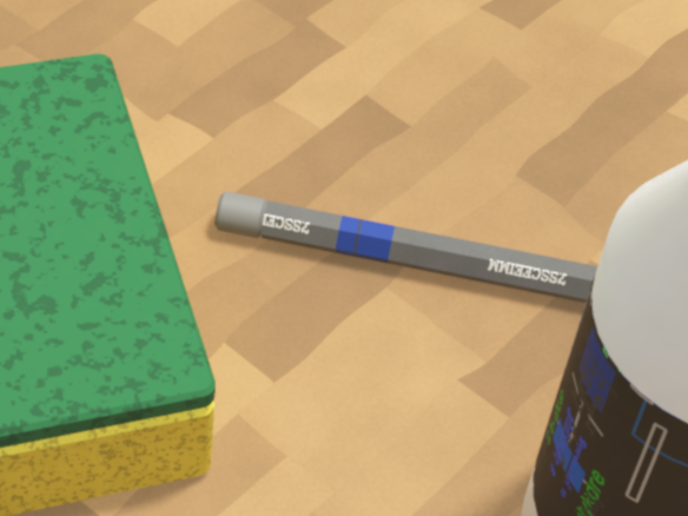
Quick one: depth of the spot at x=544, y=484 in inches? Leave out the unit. 13.8
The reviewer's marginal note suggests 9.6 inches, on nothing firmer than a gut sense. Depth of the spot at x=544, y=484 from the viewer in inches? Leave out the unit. 13.8
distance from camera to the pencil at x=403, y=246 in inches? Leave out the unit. 16.2
